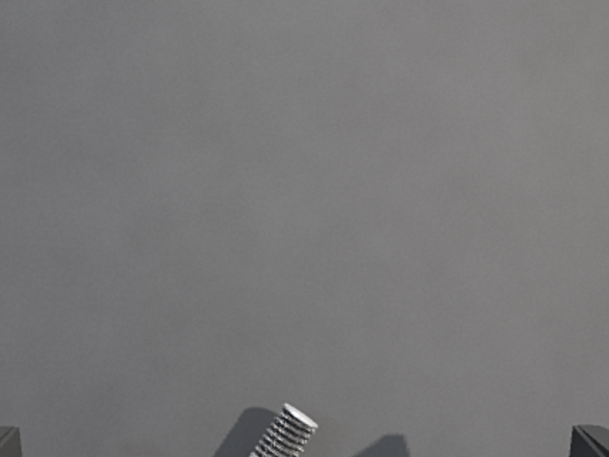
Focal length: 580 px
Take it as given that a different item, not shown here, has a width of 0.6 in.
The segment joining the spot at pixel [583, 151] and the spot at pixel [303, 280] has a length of 3.5 in.
